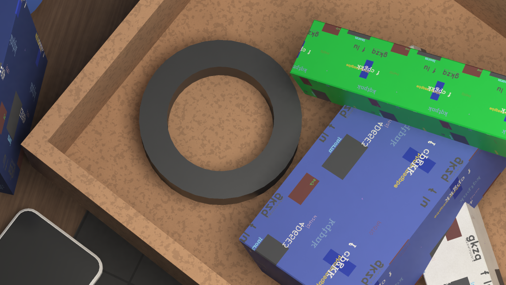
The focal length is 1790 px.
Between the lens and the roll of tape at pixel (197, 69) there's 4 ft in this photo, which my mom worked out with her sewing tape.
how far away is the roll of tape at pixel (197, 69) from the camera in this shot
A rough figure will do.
4 ft
